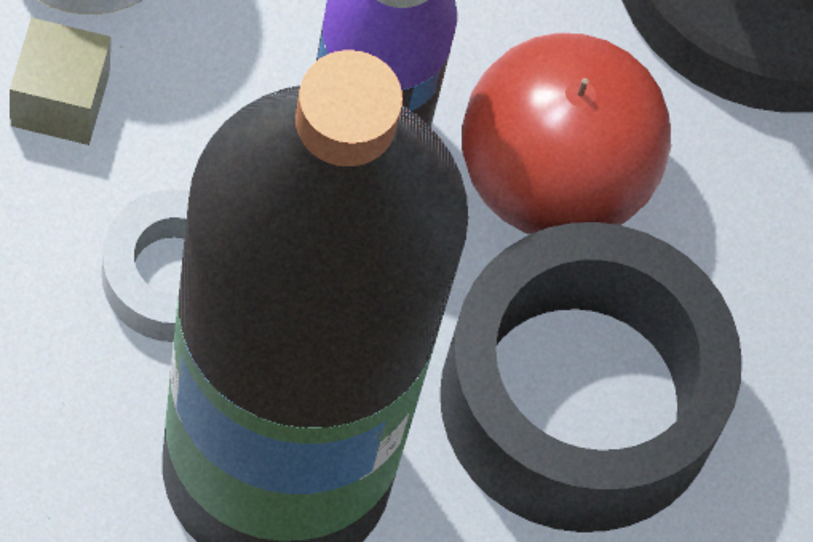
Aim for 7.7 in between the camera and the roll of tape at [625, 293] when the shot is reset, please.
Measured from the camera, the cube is 49.7 in away.
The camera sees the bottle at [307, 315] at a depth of 39.5 in.
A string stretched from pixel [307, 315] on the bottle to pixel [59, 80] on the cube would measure 11.3 in.
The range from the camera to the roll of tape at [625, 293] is 49 in.
